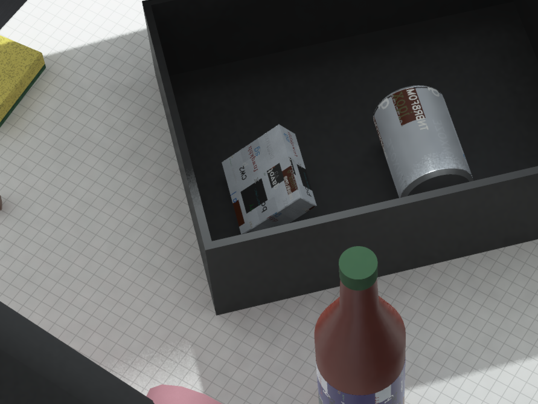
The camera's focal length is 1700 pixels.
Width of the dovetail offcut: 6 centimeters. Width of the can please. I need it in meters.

0.07

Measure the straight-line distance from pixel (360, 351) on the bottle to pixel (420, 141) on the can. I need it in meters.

0.33

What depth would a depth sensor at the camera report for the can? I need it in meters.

1.64

